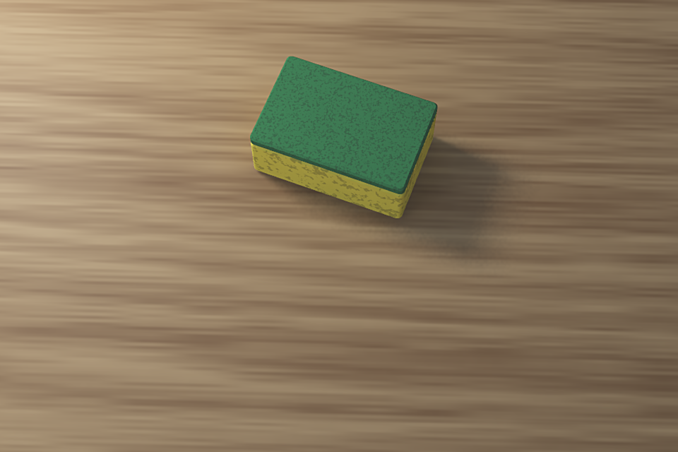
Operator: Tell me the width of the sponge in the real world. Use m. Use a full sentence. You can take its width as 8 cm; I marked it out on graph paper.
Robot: The width of the sponge is 0.08m.
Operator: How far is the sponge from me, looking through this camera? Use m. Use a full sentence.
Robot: Along the camera's viewing axis, the sponge is 0.544m out.
